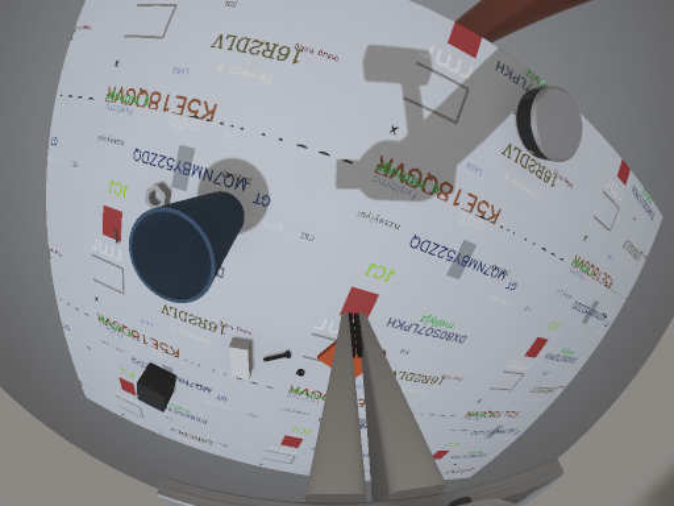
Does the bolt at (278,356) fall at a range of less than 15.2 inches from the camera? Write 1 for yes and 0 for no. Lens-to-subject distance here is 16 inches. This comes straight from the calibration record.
0
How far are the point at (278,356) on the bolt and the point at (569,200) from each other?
20 inches
